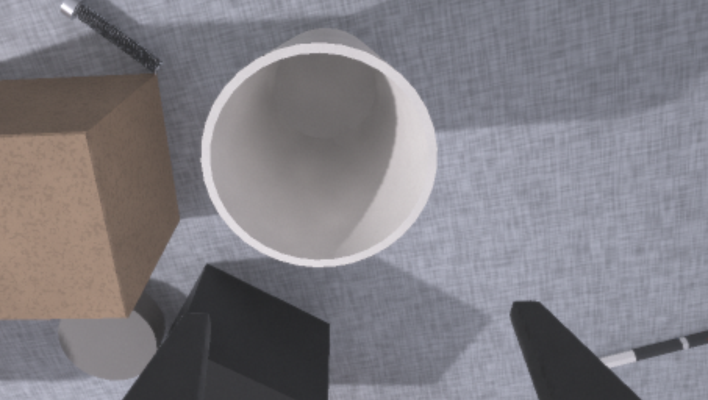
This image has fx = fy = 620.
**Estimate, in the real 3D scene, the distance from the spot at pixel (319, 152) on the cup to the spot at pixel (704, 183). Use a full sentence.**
Between the spot at pixel (319, 152) on the cup and the spot at pixel (704, 183), the distance is 198 mm.

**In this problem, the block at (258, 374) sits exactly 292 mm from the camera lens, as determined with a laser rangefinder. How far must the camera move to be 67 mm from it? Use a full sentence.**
That comes to 225 mm.

